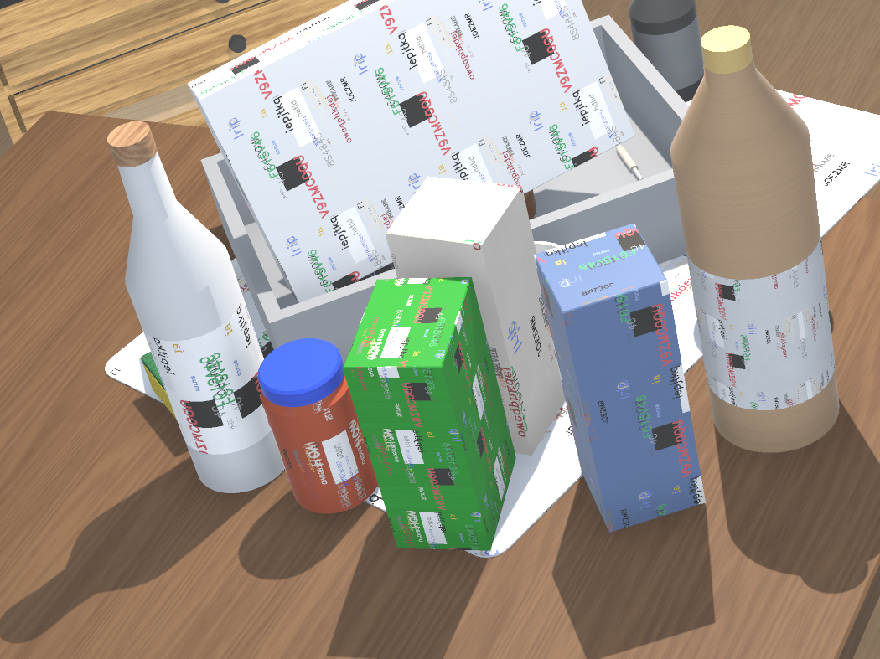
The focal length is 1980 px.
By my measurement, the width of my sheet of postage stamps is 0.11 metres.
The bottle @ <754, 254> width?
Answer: The physical width of the bottle @ <754, 254> comes out to 0.09 metres.
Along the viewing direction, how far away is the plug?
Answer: Seen from the camera, the plug lies at a depth of 1.67 metres.
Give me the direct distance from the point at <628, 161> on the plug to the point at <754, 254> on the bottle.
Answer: As the crow flies, the point at <628, 161> on the plug to the point at <754, 254> on the bottle is 0.41 metres.
